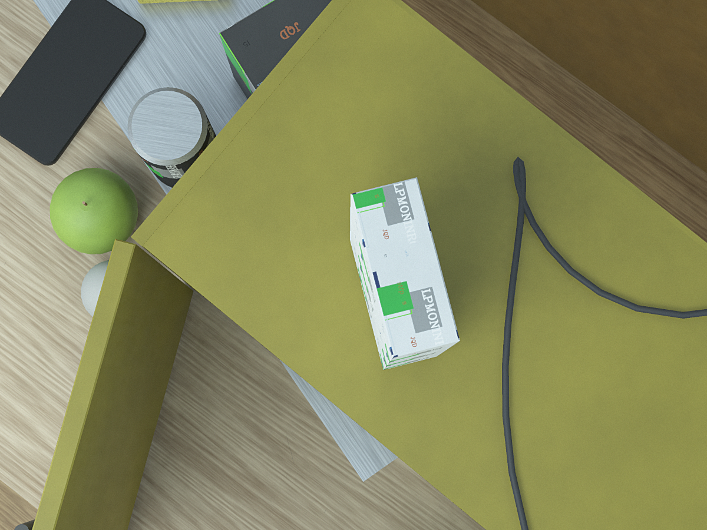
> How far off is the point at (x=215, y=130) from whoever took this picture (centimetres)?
118.7cm, roughly.
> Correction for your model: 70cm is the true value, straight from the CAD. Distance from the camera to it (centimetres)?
70cm.
